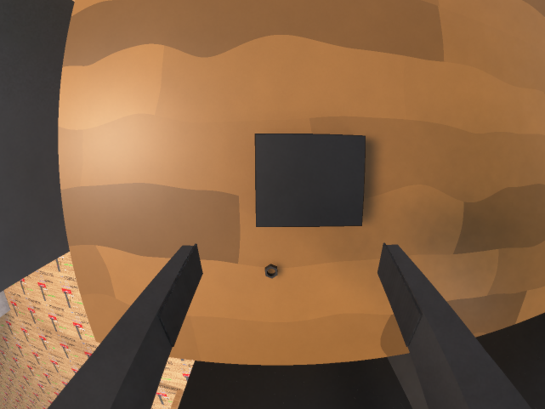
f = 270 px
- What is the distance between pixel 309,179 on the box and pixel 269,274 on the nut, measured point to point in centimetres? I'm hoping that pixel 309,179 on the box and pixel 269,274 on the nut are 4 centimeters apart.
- ~8.4 centimeters
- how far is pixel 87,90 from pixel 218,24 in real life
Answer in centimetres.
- ~12.8 centimeters
